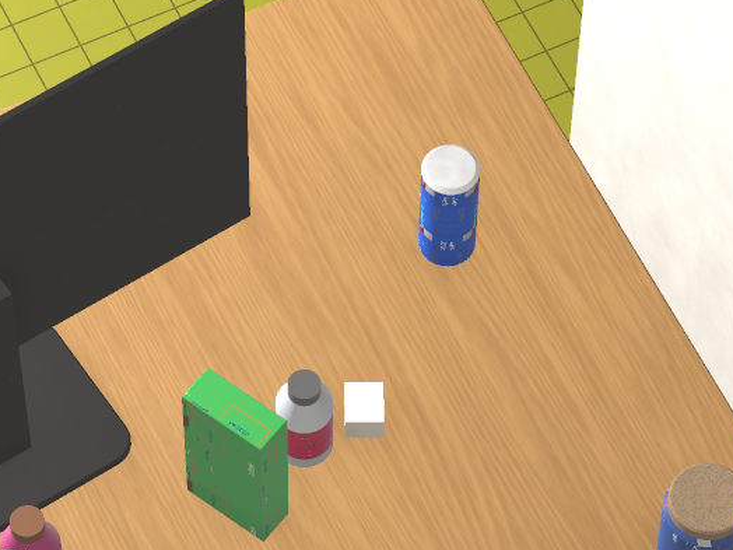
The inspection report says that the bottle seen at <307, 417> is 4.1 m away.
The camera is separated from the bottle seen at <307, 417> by 4.1 m.
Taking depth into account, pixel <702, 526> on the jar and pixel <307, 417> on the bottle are 0.4 m apart.
